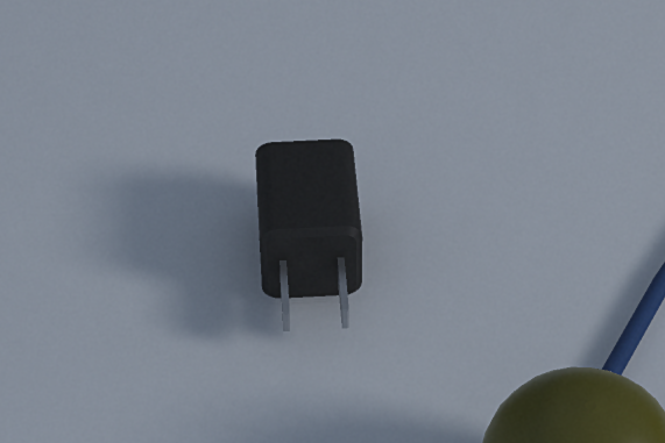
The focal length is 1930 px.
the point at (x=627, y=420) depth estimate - 36.1 cm.
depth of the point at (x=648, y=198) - 45.5 cm.
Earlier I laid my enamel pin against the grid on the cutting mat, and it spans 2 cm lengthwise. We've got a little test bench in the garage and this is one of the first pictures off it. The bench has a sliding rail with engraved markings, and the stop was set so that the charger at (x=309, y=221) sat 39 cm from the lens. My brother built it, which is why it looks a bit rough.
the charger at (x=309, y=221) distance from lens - 39 cm.
